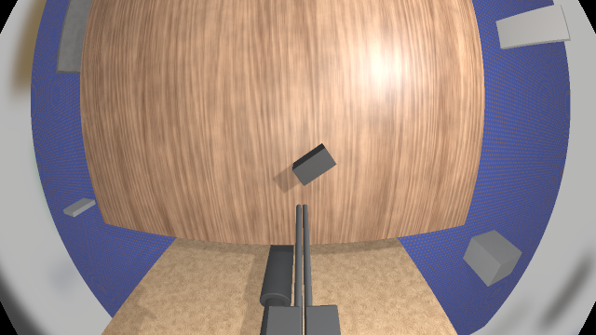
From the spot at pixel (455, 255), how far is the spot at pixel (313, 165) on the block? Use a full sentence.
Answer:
The Euclidean distance from the spot at pixel (313, 165) on the block to the spot at pixel (455, 255) measures 2.172 m.
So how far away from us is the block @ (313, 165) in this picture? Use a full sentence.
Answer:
Seen from the camera, the block @ (313, 165) lies at a depth of 0.337 m.
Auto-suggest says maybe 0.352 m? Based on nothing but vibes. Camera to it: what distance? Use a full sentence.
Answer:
Seen from the camera, the block @ (313, 165) lies at a depth of 0.337 m.
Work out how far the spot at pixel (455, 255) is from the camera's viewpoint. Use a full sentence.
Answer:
The spot at pixel (455, 255) has a depth from the camera of 1.503 m.
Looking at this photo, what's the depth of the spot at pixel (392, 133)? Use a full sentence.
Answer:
The scene depth at the spot at pixel (392, 133) is 0.369 m.
